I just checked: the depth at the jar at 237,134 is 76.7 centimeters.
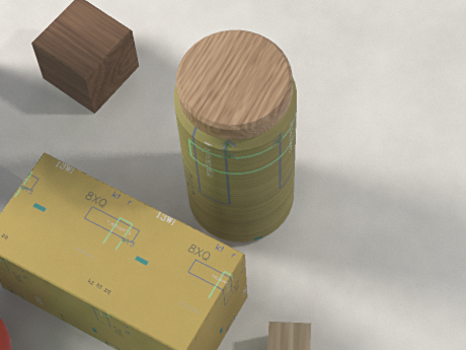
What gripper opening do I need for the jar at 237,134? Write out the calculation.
Depth = 76.7 cm (as stated)
Edge pixels: (179, 135), (295, 135)
Size in the image = 295 - 179 = 116 px
Focal length ~ 1190 px
Real size = depth * size in the image / focal length = 76.7 * 116 / 1190 = 7.5 cm
